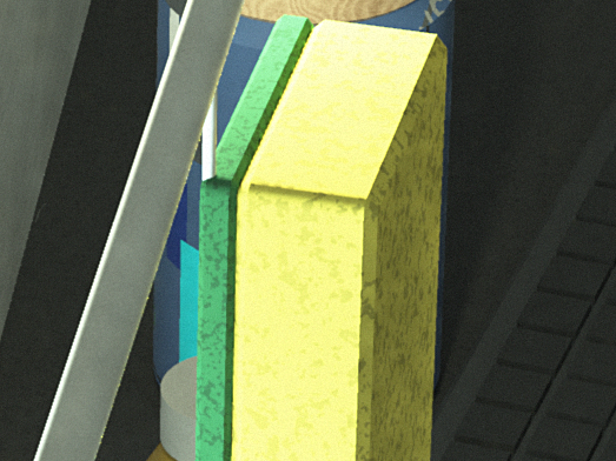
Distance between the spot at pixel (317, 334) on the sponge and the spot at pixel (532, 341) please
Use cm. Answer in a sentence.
The straight-line distance between the spot at pixel (317, 334) on the sponge and the spot at pixel (532, 341) is 62.7 centimetres.
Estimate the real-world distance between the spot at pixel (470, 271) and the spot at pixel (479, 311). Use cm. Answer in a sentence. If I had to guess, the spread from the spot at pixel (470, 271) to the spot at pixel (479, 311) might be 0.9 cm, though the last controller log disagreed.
A string stretched from the spot at pixel (470, 271) to the spot at pixel (479, 311) would measure 2 centimetres.
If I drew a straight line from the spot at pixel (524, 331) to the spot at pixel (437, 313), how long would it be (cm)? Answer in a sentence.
The direct distance between the spot at pixel (524, 331) and the spot at pixel (437, 313) works out to 2.9 centimetres.
